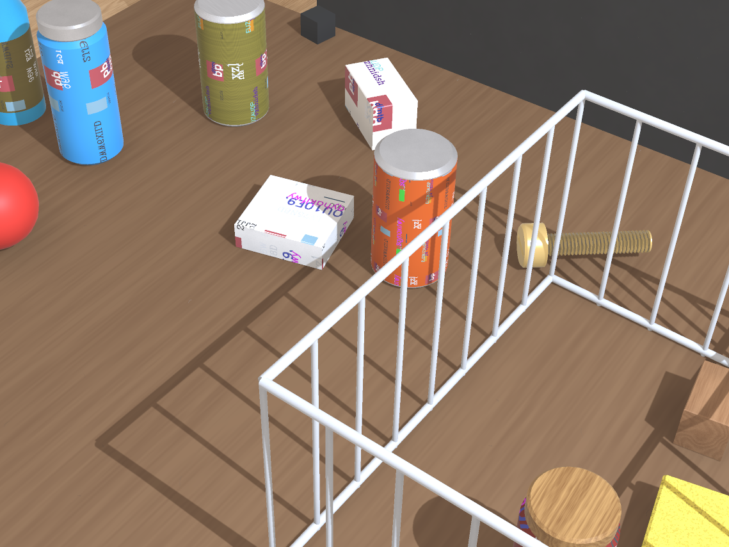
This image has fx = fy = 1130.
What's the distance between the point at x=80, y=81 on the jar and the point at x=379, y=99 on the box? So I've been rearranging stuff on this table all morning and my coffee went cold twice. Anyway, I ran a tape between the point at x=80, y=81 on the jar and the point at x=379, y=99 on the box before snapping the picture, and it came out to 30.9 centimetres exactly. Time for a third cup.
30.9 centimetres
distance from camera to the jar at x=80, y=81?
112.6 centimetres
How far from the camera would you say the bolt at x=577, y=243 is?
108.2 centimetres
